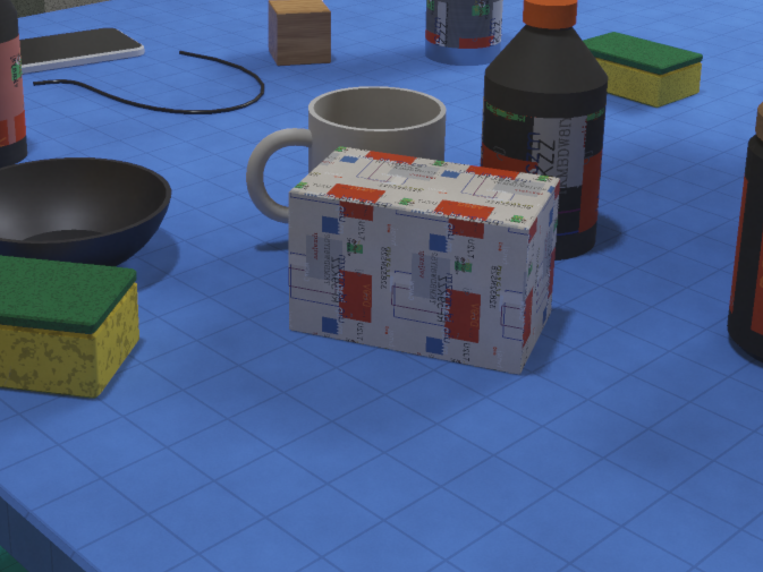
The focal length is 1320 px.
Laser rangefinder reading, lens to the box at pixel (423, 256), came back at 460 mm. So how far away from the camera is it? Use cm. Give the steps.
Distance: about 46.0 cm (as stated)
So the depth is 46.0 cm.
